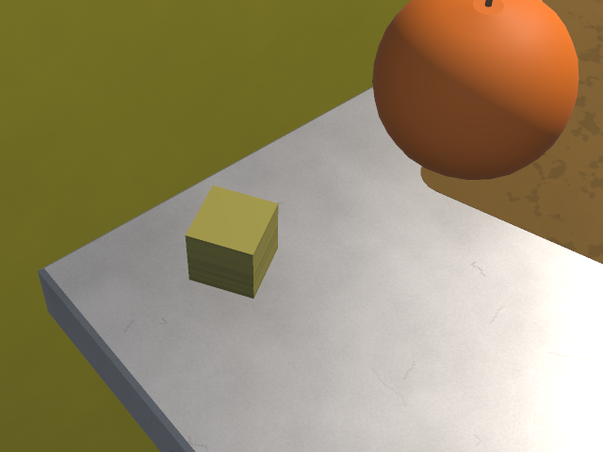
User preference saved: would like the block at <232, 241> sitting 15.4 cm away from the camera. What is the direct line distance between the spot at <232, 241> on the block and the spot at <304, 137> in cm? Roughly 8.5 cm.
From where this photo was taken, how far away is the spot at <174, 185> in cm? 71.6 cm or so.
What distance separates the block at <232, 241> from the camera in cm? That's 38.8 cm.
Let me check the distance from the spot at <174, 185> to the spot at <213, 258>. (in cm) It's about 32.8 cm.
